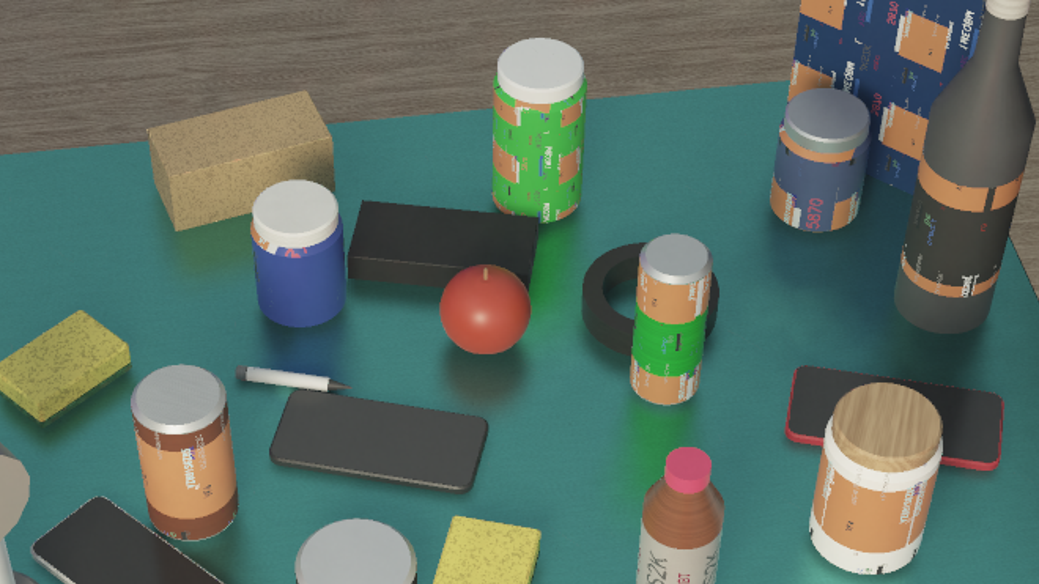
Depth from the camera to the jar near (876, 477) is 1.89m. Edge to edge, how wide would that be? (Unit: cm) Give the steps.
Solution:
Depth ~ 189.0 cm (as stated)
Endpoints: (821, 465), (933, 491)
Apparent size = sqrt((933 - 821)**2 + (491 - 465)**2) = 115 px
Focal length ~ 2210 px
Physical size = depth * apparent size / focal length = 189.0 * 115 / 2210 = 9.8 cm
